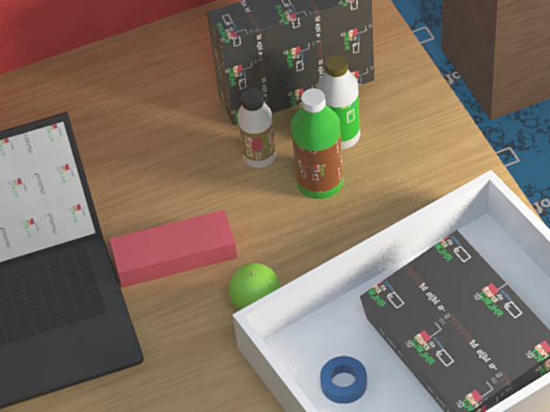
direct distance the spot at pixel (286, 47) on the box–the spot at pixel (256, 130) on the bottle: 0.13 m
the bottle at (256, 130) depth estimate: 2.1 m
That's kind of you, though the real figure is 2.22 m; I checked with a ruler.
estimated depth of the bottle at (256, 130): 2.22 m
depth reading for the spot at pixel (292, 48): 2.26 m
